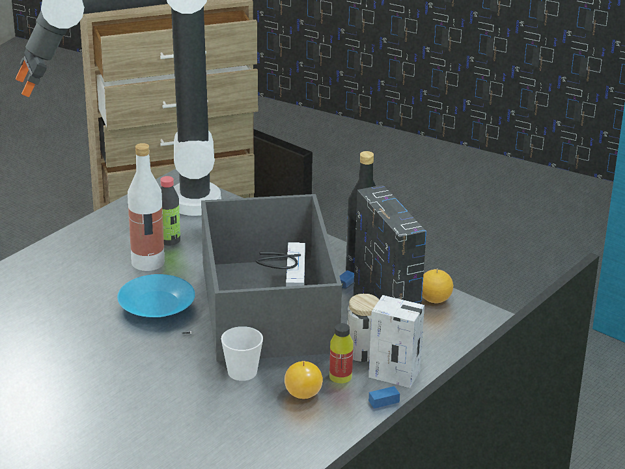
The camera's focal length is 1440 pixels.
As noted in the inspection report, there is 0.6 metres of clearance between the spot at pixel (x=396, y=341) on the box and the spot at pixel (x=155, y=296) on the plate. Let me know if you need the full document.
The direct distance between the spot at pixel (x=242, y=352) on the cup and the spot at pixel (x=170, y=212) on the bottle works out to 0.6 metres.
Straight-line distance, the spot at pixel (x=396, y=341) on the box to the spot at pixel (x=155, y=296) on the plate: 0.6 metres.
